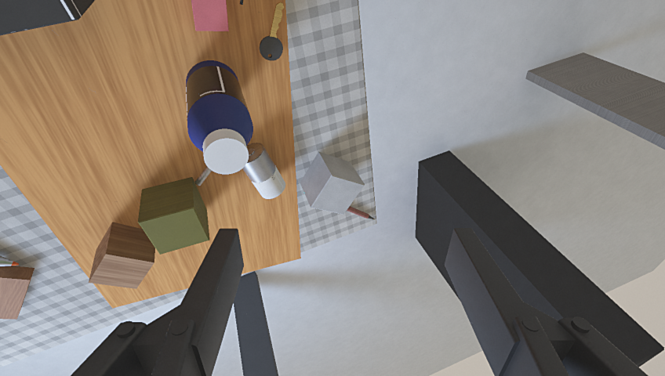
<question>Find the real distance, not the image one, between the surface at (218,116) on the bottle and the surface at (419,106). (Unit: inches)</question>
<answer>Approx. 49 inches.</answer>
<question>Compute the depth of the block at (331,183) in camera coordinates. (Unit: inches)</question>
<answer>Approx. 15.1 inches.</answer>
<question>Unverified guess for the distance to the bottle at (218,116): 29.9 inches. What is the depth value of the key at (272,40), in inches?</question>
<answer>Approx. 12.2 inches.</answer>
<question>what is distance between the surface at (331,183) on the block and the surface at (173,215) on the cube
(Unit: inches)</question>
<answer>Approx. 6.7 inches.</answer>
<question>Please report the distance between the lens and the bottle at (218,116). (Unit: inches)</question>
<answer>Approx. 9.3 inches.</answer>
